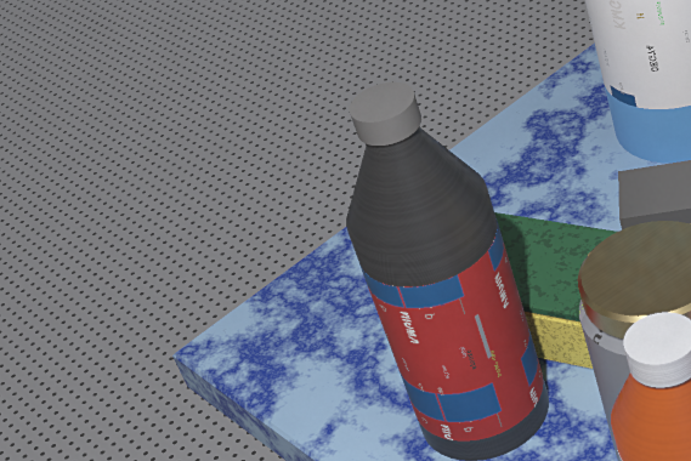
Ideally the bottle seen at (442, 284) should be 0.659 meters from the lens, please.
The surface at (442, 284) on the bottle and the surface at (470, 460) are 0.118 meters apart.
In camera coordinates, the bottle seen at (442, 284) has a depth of 0.75 meters.
